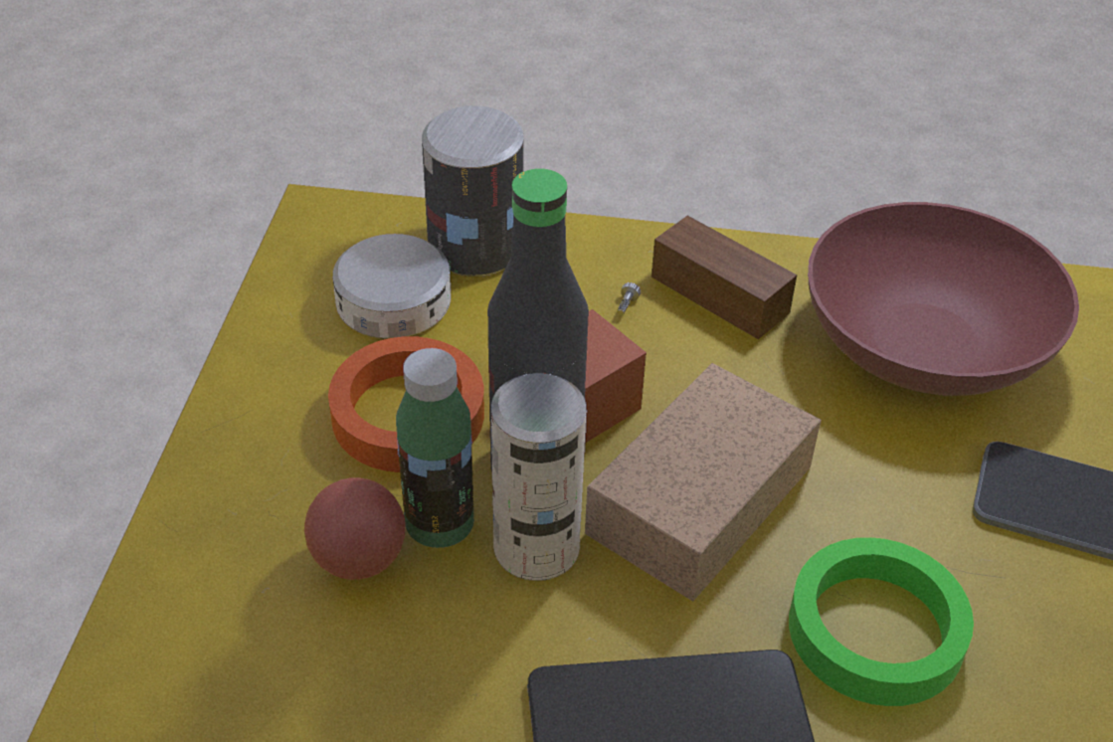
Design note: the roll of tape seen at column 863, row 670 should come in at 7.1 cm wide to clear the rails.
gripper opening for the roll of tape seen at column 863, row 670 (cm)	9.8
